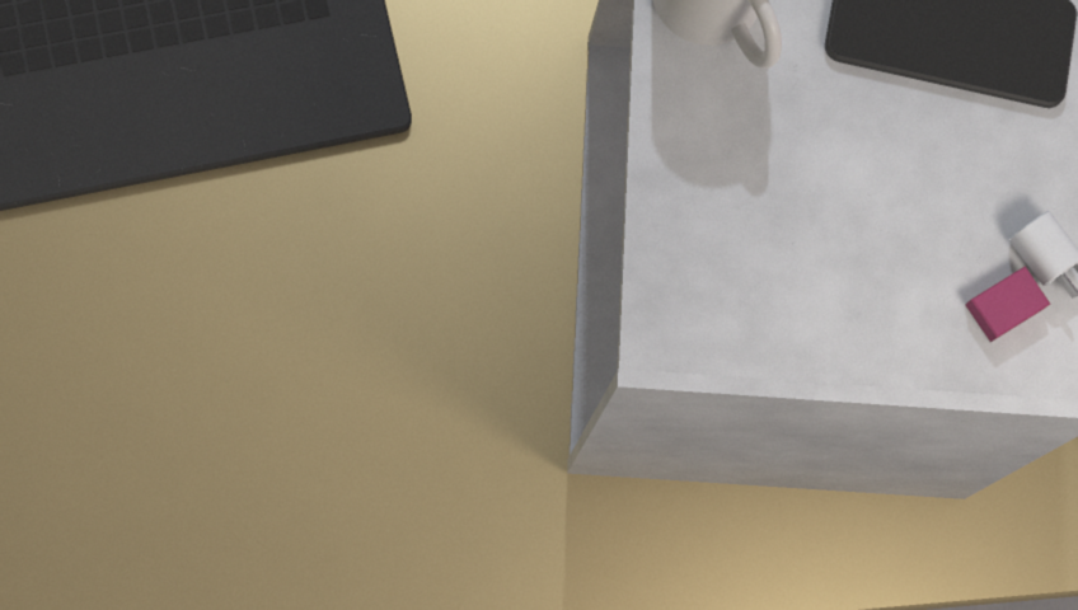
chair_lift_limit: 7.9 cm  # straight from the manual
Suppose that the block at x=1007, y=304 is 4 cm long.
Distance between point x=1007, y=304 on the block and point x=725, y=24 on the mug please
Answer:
About 22 cm.
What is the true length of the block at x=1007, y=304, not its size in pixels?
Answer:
4 cm.
